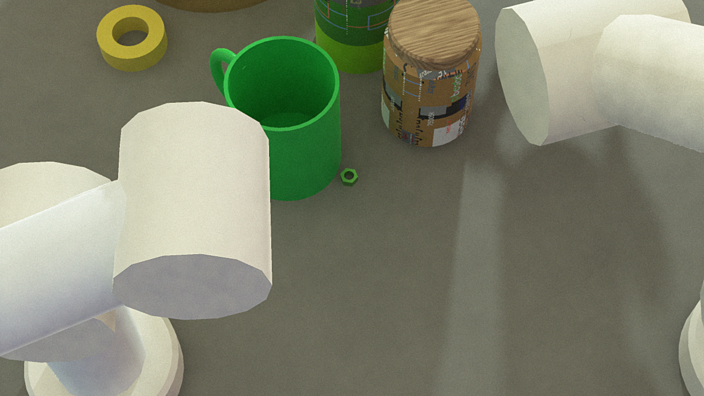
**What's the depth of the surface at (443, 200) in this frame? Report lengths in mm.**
approx. 883 mm

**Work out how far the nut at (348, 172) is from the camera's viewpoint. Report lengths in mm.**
approx. 892 mm

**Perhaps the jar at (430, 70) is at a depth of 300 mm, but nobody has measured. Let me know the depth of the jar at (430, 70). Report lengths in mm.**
approx. 812 mm

